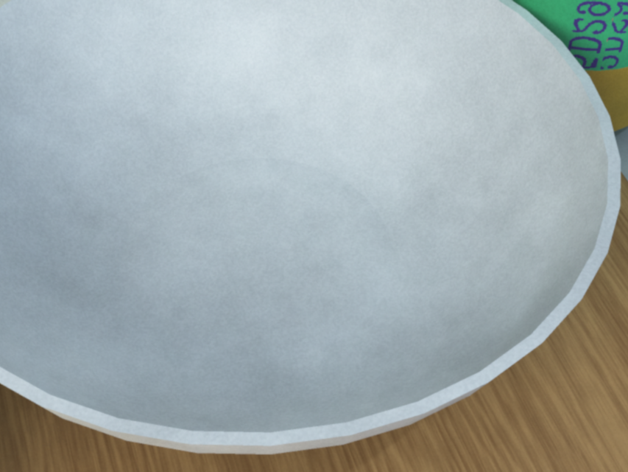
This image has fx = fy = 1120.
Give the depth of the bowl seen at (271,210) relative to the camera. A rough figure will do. The bowl seen at (271,210) sits about 0.32m away.
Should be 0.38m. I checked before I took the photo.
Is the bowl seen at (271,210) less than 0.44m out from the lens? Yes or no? yes
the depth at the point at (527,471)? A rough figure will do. It's 0.32m away.
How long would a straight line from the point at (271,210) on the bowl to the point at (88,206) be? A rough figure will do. I get 0.06m.
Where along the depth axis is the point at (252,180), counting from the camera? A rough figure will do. That's 0.39m.
